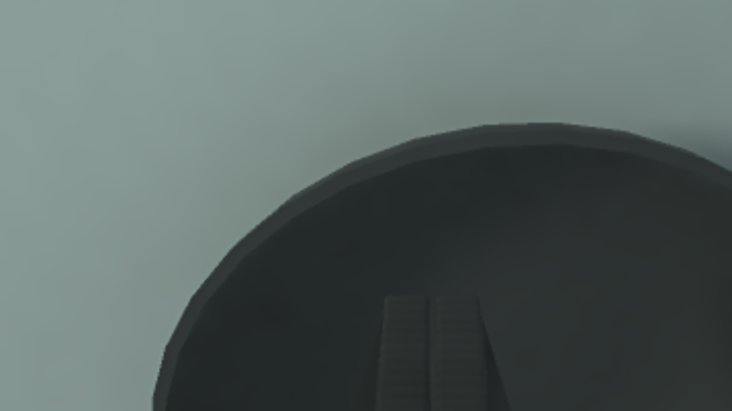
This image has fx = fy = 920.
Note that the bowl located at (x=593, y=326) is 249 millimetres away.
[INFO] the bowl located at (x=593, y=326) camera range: 249 millimetres
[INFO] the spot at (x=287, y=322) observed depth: 242 millimetres
